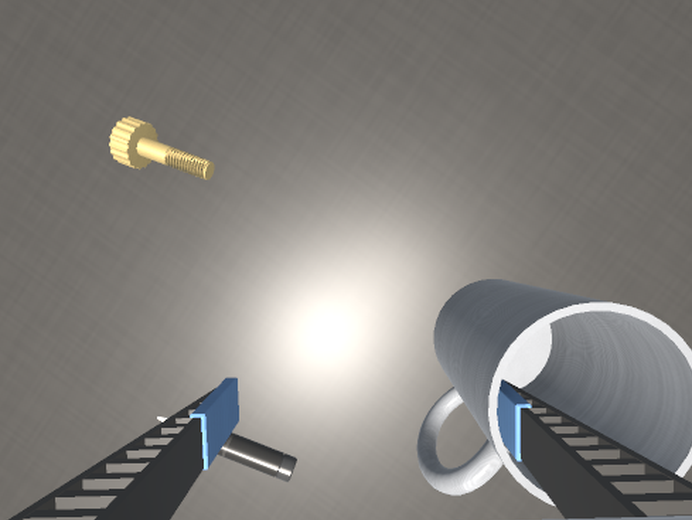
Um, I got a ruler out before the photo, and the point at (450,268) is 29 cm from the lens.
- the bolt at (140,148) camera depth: 27.6 cm
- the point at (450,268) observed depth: 29 cm
